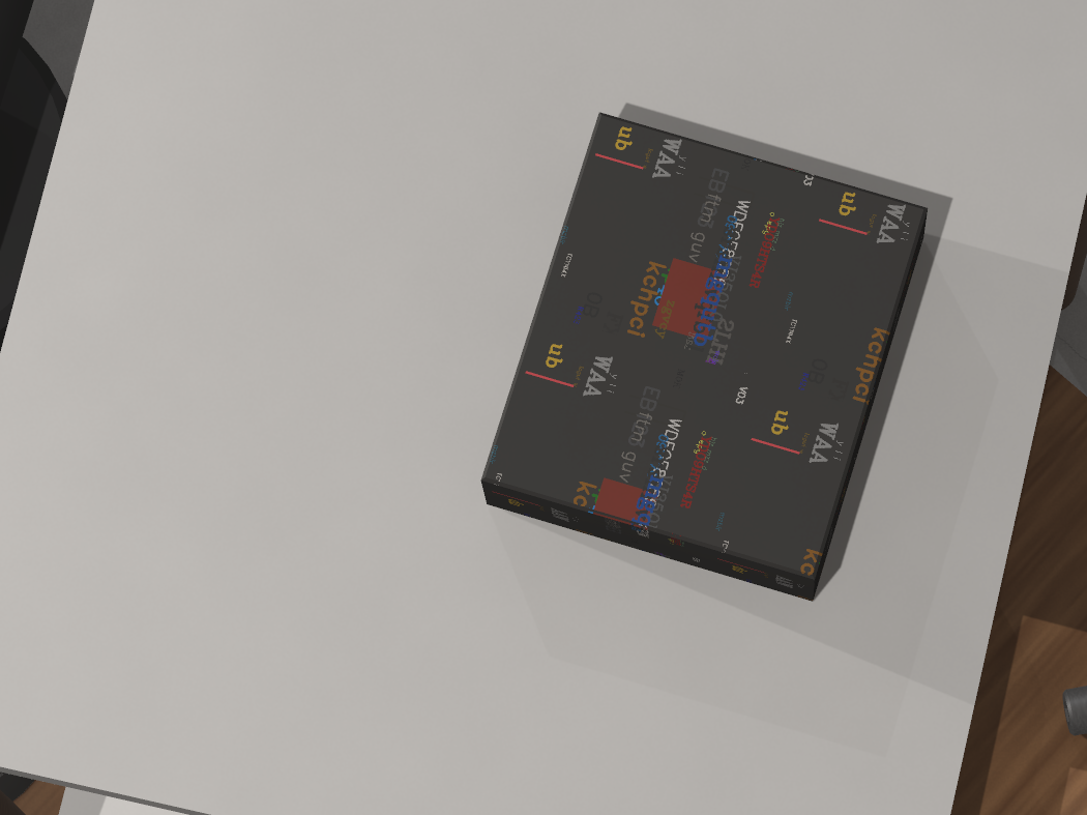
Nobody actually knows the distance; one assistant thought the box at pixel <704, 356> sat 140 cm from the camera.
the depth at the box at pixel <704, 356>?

About 111.9 cm

